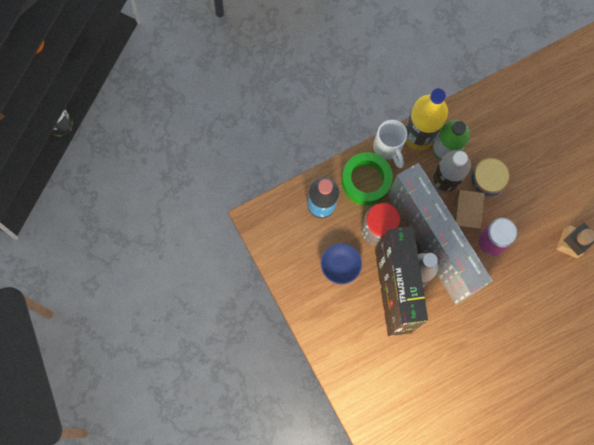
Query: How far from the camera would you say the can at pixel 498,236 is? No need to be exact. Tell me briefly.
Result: The depth is 2.4 meters.
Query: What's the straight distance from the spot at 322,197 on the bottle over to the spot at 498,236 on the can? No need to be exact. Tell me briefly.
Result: I'd say 0.4 meters.
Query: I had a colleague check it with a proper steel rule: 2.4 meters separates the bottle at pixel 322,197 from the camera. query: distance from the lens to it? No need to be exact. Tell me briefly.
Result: No need to estimate: it's 2.4 meters.
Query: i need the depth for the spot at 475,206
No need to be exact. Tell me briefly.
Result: The depth is 2.5 meters.
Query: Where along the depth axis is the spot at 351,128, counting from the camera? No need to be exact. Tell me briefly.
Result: It's 3.6 meters away.
